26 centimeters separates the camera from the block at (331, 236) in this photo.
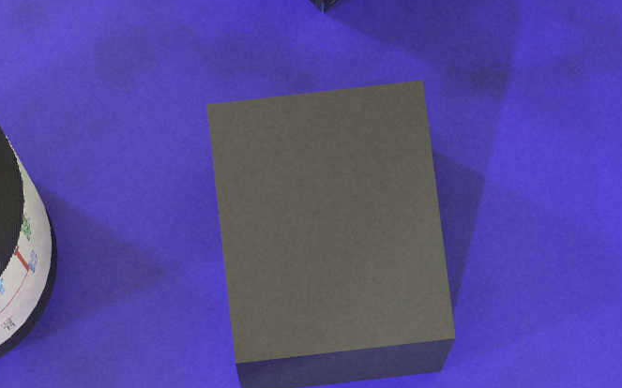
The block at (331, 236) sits 26 centimeters from the camera.
